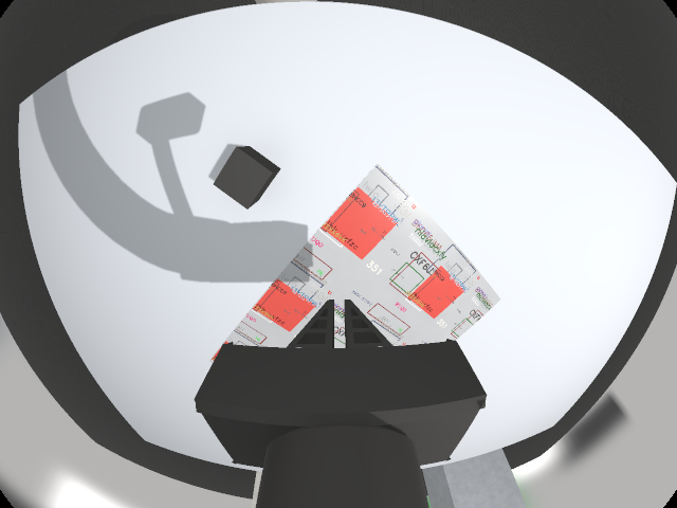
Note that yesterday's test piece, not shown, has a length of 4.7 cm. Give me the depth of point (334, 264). 22.9 cm
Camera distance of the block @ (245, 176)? 16.4 cm
